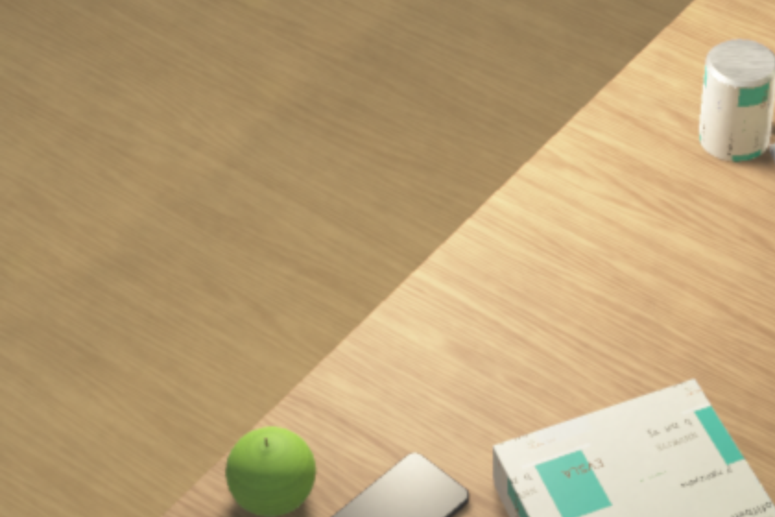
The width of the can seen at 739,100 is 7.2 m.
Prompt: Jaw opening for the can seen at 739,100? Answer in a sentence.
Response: It looks closer to 0.07 m, so I'd double-check that 7.2 m.

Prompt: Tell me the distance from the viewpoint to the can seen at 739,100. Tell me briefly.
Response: About 1.89 m from the camera.

